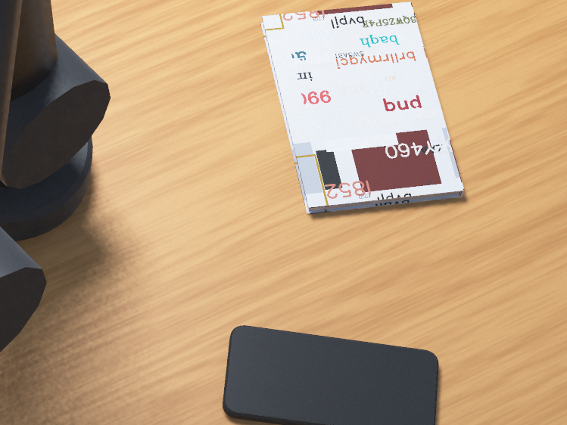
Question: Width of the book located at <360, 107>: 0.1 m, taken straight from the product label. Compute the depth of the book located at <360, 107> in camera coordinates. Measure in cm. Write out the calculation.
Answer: Physical size = 10.0 cm (given)
Edge pixels: (286, 125), (435, 88)
Size in pixels = sqrt((435 - 286)^2 + (125 - 88)^2) = 154 px
Focal length: about 2470 px
Distance = focal length * physical size / size in pixels = 2470 * 10.0 / 154 = 160.4 cm
